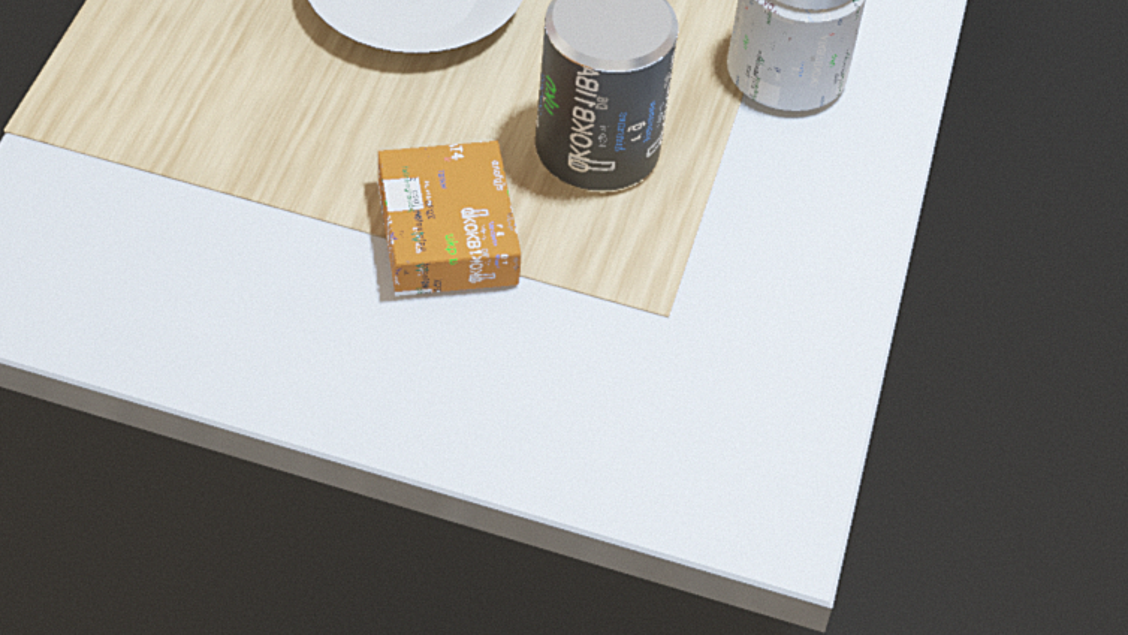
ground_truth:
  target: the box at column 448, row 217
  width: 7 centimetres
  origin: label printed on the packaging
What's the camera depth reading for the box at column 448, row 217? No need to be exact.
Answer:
117 centimetres.
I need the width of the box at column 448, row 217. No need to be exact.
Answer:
7 centimetres.
